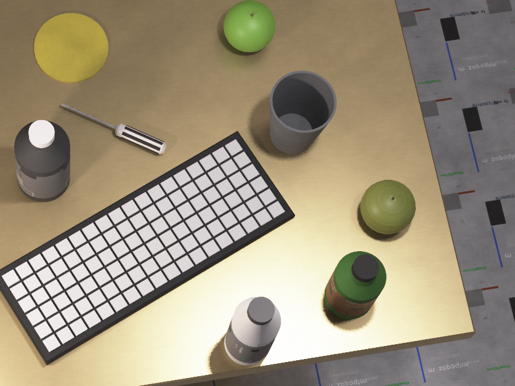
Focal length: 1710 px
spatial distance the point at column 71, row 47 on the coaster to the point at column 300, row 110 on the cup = 0.3m.
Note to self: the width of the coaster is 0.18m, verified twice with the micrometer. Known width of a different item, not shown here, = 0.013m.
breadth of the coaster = 0.18m.
